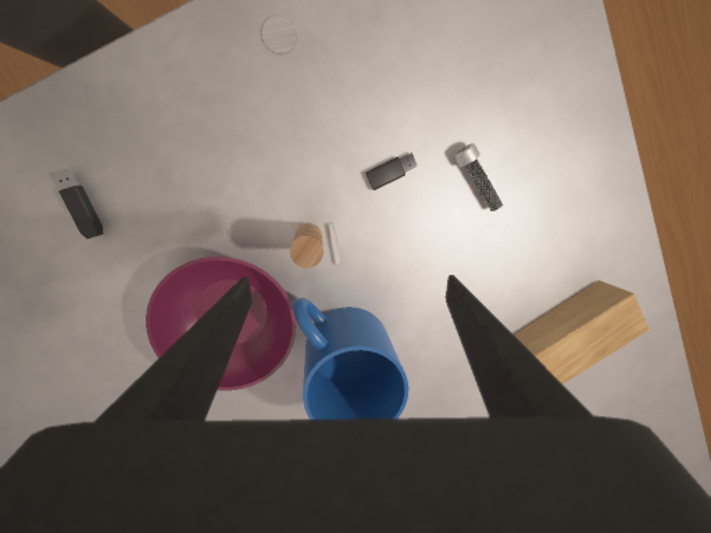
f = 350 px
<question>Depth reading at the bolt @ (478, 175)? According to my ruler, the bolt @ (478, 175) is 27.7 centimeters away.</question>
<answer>27.7 centimeters</answer>
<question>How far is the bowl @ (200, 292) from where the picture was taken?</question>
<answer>about 28.6 centimeters</answer>
